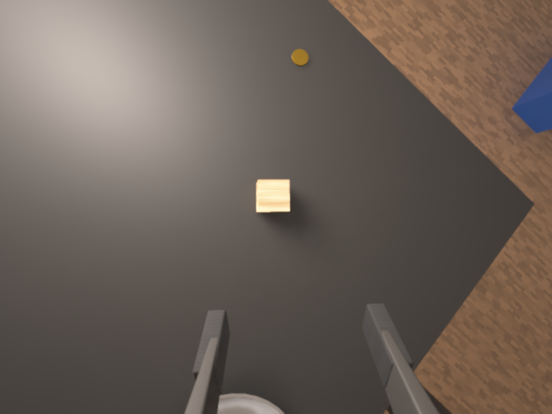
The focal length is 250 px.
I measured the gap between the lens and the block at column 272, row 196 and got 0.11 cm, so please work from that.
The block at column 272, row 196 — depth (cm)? 0.11 cm can't be right. It looks like about 23.7 cm.
